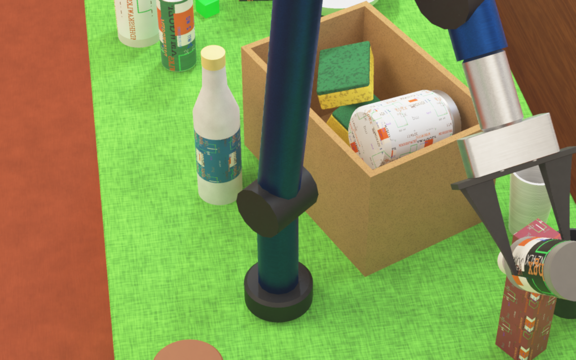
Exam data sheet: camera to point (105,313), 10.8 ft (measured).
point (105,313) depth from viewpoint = 10.8 ft
